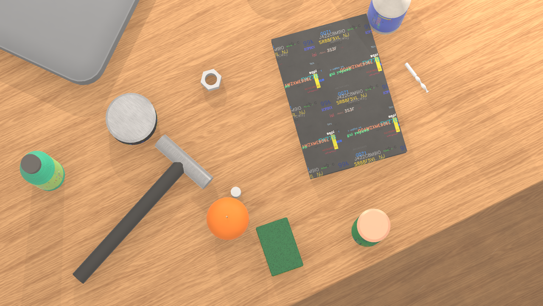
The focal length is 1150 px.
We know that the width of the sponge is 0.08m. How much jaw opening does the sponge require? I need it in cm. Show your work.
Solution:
Real size ≈ 8.0 cm, as given
So the width is 8.0 cm.
